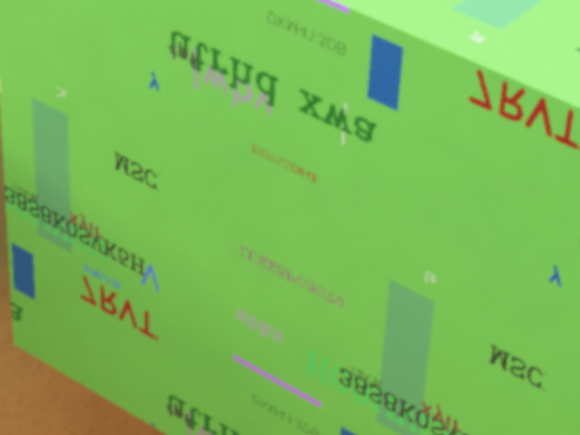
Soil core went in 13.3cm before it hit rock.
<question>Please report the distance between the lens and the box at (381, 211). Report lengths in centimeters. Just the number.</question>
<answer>51</answer>
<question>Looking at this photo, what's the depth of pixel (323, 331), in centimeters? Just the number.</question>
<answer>54.6</answer>
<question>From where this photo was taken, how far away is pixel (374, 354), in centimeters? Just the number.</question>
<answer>53.7</answer>
